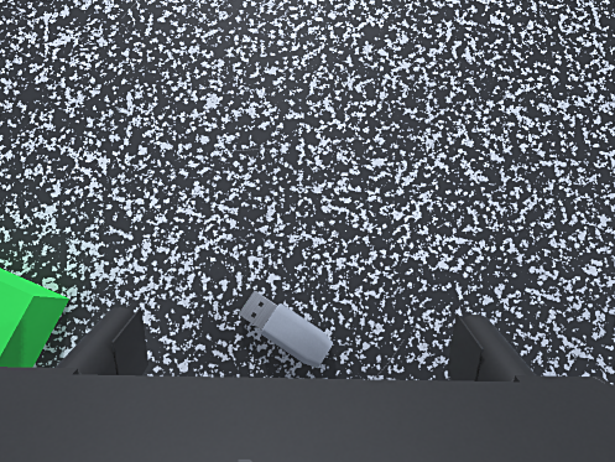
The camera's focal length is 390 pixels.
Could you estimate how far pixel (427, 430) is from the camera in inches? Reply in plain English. 2.6 inches or so.
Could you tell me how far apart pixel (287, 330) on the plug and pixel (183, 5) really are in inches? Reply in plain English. I'd say 6.8 inches.
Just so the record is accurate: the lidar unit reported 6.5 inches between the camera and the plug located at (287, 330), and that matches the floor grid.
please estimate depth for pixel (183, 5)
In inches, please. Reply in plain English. It's 8.3 inches away.
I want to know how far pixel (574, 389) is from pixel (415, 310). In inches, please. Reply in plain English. Straight line: 3.7 inches.
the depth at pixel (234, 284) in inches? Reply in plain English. 7 inches from the camera.
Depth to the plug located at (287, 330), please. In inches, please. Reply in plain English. Based on your figure, 6.5 inches.
